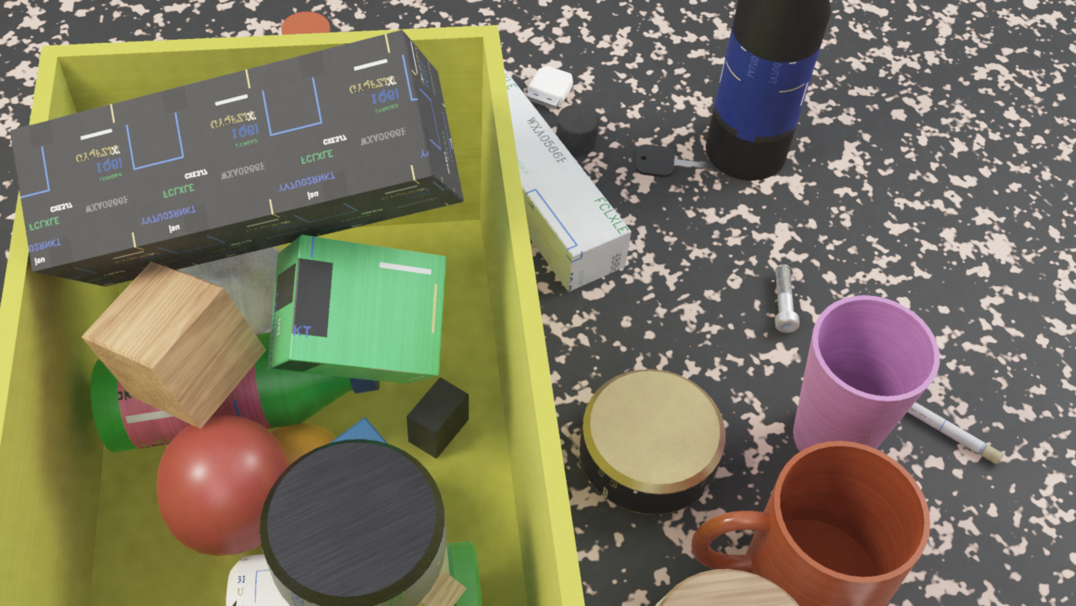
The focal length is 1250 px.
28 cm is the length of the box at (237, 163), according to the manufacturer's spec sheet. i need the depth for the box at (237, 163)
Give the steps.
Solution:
True span ≈ 28.0 cm (your figure)
Endpoints: (23, 212), (446, 112)
Apparent span = √((446 − 23)² + (212 − 112)²) = 435 px
Depth = focal length × true span ÷ apparent span = 1250 × 28.0 ÷ 435 = 80.5 cm
